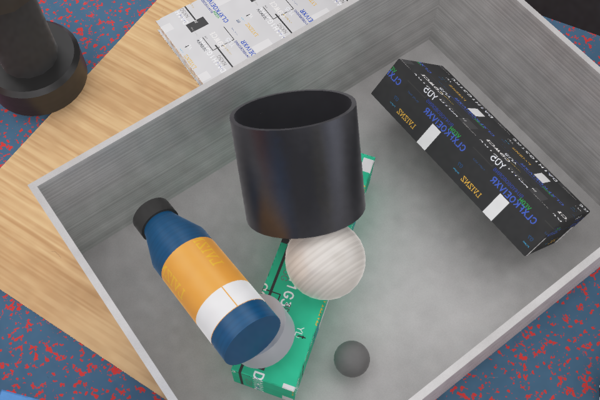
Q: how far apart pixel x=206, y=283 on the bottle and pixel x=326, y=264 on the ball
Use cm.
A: 8.1
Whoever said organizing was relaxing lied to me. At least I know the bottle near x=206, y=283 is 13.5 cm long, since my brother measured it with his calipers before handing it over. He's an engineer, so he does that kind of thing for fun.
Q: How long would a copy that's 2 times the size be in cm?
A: 27
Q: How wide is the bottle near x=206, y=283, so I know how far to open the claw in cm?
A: 4.2
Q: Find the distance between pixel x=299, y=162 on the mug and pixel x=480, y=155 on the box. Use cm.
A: 15.6
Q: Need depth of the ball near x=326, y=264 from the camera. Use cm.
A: 48.5
